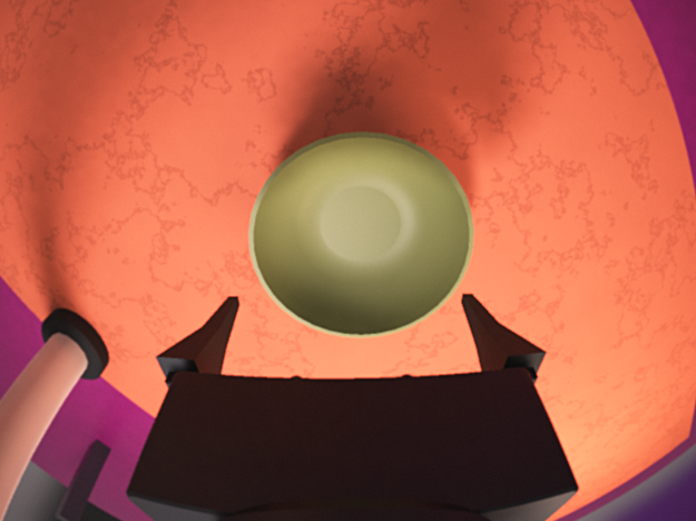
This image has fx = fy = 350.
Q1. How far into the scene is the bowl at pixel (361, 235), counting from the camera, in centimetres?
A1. 24.4 cm

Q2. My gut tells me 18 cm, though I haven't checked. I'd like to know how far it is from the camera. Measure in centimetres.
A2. 24.4 cm

